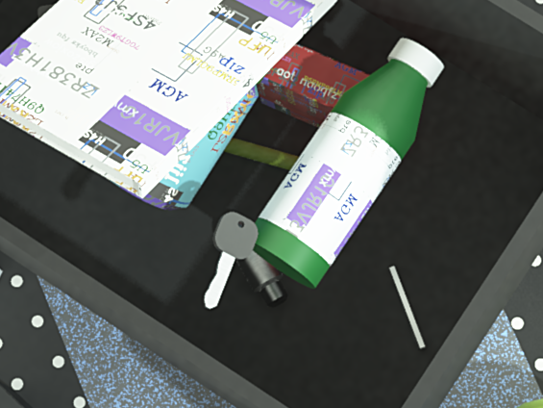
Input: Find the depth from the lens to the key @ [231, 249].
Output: 1138 millimetres
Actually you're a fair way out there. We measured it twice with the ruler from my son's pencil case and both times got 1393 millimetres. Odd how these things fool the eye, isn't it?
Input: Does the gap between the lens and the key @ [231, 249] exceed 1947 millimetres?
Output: no
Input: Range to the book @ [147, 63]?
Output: 1378 millimetres
